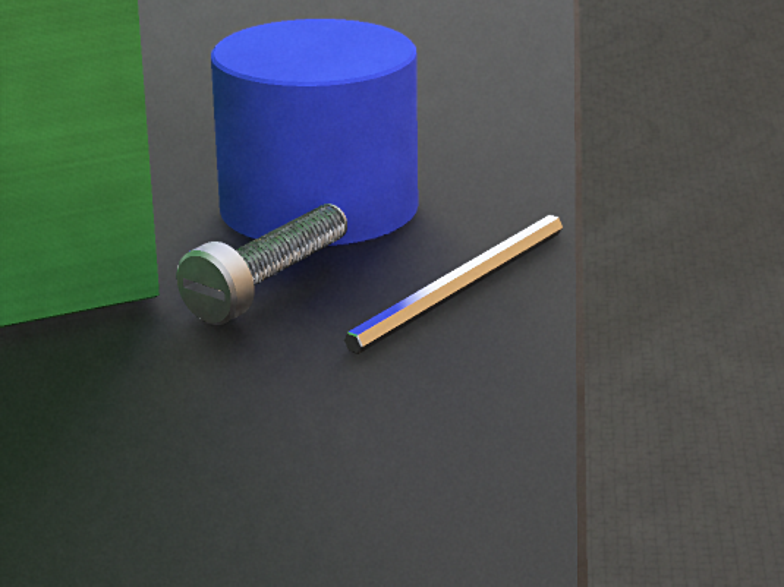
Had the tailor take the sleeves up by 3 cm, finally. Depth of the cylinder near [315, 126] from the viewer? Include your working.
Physical span ≈ 5.2 cm
Edges: (216, 133), (416, 133)
Span in the image = 416 - 216 = 200 px
Focal length ≈ 1870 px
Distance from the camera = focal length · physical span / span in the image = 1870 · 5.2 / 200 = 48.6 cm
